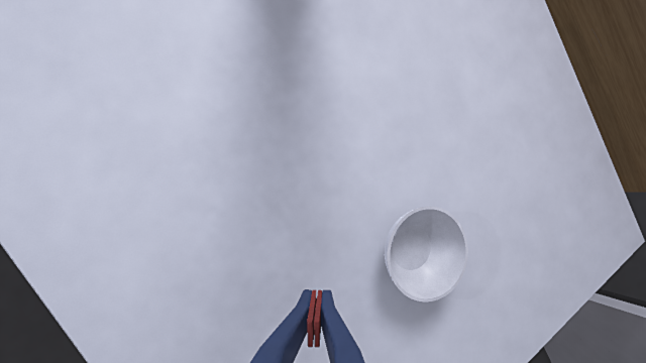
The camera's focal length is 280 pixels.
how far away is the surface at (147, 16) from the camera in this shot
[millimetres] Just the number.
243
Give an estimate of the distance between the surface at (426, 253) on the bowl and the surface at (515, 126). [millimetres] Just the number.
204
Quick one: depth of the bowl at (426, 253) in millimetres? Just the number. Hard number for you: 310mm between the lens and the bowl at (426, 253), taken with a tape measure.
310
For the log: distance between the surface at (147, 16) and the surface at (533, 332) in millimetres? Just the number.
546
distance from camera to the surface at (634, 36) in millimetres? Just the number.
442
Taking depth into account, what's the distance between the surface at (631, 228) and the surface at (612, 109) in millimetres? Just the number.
233
